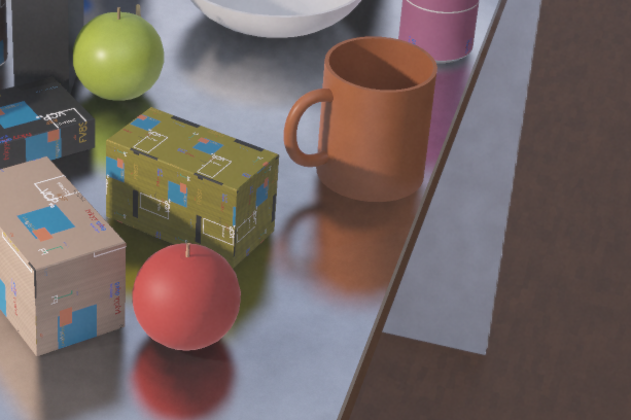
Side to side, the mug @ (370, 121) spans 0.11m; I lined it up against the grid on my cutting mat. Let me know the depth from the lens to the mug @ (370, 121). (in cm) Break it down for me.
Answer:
Physical size ≈ 11.0 cm (from the question)
Opposite edges: (291, 108), (429, 125)
Size in pixels = √((429 − 291)² + (125 − 108)²) = 139 px
Focal length ≈ 1690 px
Distance from the camera = focal length × physical size / size in pixels = 1690 × 11.0 / 139 = 133.7 cm
